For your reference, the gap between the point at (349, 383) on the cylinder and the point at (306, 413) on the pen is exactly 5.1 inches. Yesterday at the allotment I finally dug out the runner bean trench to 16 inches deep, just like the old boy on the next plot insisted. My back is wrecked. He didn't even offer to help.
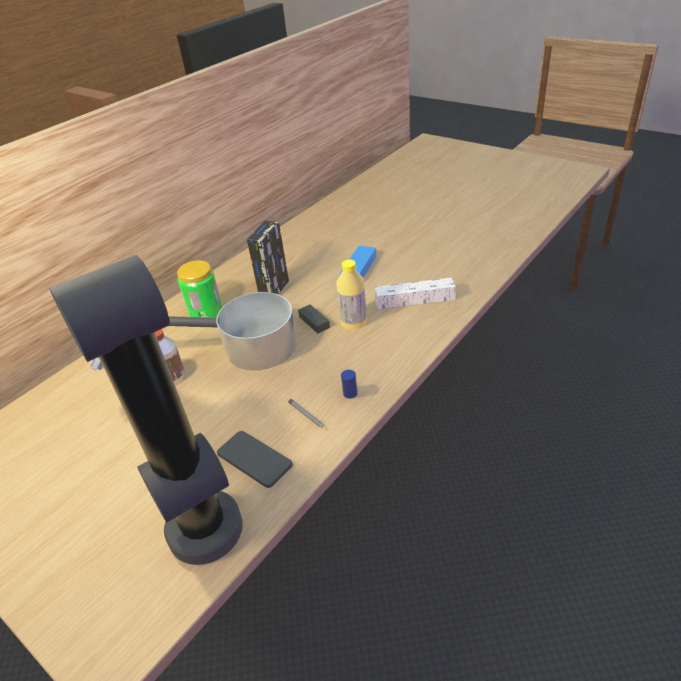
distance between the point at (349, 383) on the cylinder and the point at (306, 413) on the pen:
5.1 inches
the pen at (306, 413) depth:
57.3 inches
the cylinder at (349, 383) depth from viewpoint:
57.6 inches
